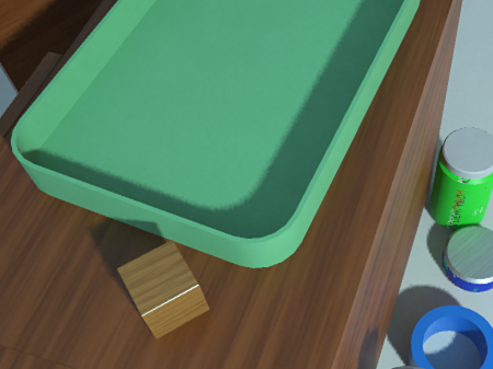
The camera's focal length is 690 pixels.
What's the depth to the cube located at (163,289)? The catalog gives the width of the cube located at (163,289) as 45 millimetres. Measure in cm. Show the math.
Real span = 4.5 cm (given)
Endpoints: (136, 303), (192, 274)
Span in pixels = √((192 − 136)² + (303 − 274)²) = 63 px
Distance from the camera = focal length × real span / span in pixels = 690 × 4.5 / 63 = 49.3 cm
